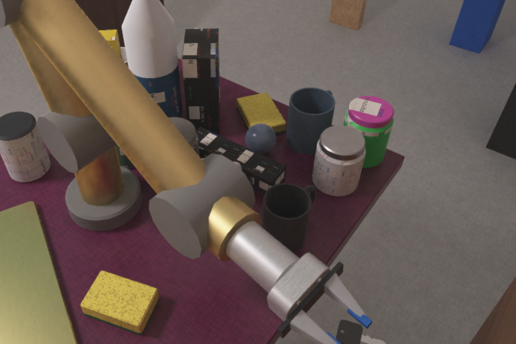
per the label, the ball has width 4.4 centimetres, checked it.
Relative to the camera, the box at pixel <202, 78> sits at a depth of 70.8 centimetres.
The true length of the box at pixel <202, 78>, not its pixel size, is 14.6 centimetres.
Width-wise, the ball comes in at 4.4 centimetres.
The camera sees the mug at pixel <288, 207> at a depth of 64.2 centimetres.
